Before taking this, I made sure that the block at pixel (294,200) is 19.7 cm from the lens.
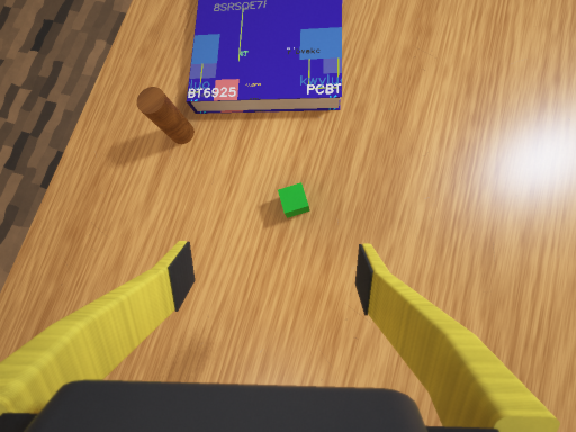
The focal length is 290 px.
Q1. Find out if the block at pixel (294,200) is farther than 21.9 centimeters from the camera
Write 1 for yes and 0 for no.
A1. 0

